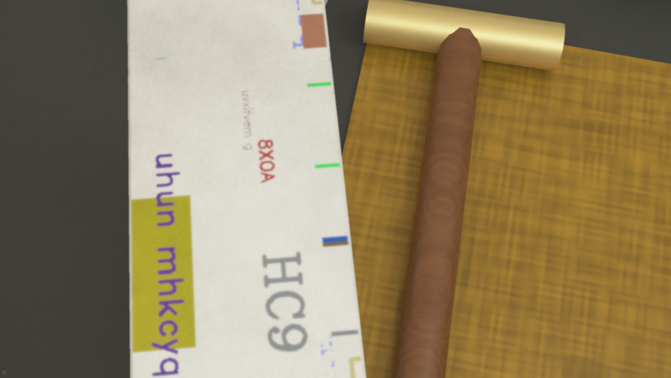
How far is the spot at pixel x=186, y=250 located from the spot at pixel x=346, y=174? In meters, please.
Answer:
0.26 m
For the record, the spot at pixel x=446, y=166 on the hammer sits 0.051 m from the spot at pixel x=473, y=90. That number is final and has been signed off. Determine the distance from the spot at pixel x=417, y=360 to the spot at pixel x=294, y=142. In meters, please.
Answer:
0.201 m
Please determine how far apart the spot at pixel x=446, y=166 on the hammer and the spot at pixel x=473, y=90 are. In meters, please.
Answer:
0.051 m
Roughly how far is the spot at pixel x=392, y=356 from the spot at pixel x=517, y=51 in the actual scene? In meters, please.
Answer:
0.182 m
